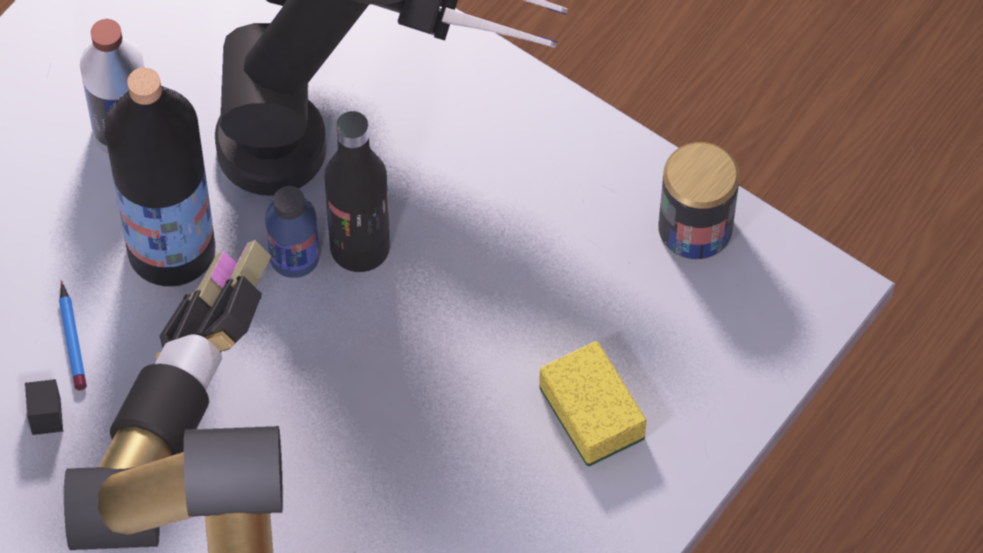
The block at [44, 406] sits 3.21m from the camera.
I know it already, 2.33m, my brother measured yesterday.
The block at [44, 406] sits 2.33m from the camera.
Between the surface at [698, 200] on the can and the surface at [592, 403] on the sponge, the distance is 0.16m.
